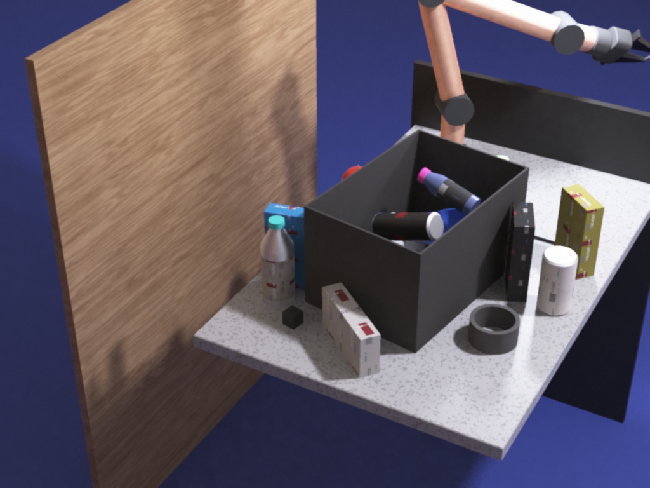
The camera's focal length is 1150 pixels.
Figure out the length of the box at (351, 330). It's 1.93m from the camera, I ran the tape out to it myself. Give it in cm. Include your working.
Distance = 193.0 cm (as stated)
Edges: (322, 287), (379, 370)
Size in the image = √((379 − 322)² + (370 − 287)²) = 101 px
True size = distance × size in the image ÷ focal length = 193.0 × 101 ÷ 1150 = 17.0 cm
